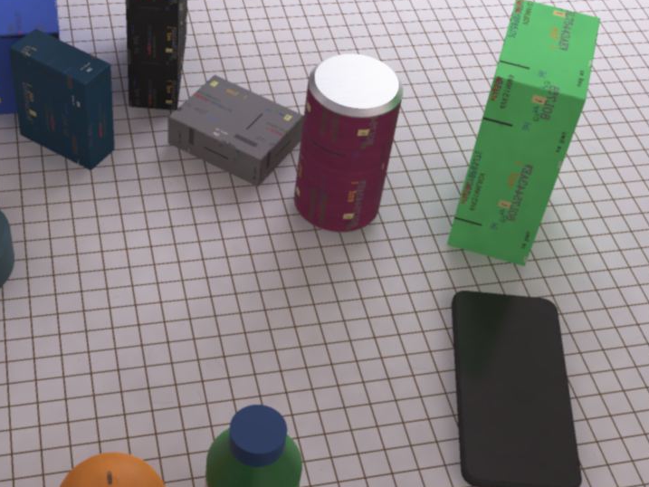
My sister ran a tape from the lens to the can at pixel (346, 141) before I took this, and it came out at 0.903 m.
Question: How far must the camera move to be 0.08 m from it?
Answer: 0.823 m

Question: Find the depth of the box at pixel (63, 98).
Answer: 0.96 m

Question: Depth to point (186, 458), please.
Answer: 0.815 m

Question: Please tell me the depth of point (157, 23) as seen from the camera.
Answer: 1.001 m

